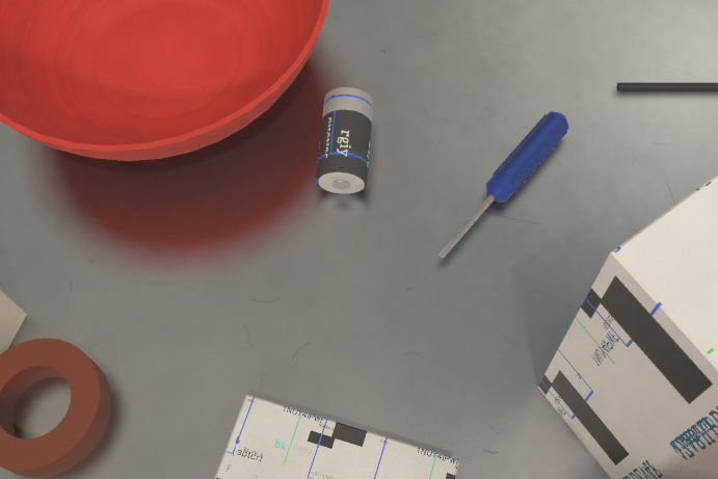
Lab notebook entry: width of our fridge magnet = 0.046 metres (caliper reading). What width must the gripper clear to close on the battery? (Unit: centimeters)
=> 2.5
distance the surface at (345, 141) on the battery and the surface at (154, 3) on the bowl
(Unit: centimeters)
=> 15.7
